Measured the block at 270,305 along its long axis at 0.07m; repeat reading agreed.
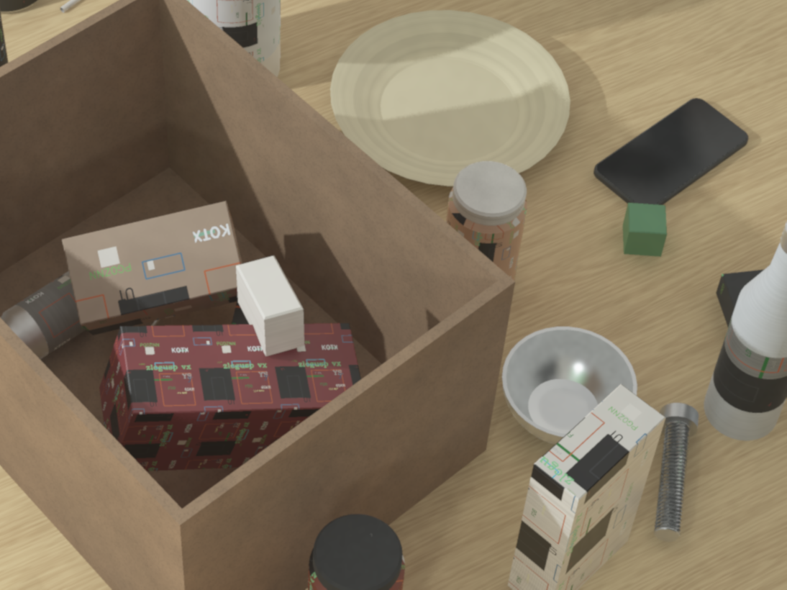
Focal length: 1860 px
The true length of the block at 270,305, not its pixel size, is 0.07m.
